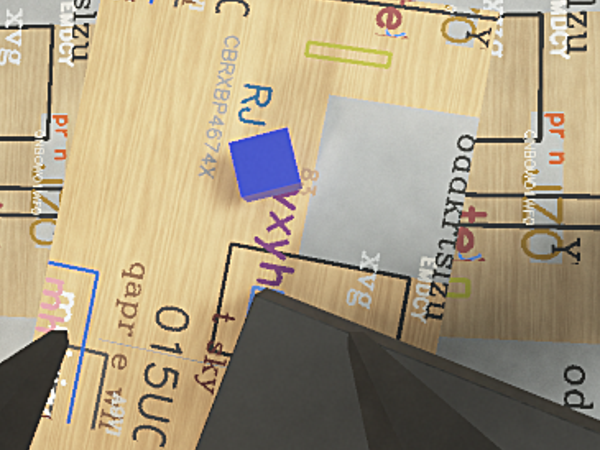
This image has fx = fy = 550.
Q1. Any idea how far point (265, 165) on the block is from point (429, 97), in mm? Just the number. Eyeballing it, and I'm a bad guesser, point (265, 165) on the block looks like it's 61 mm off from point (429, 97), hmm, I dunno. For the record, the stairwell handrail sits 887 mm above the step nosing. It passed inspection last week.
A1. 100

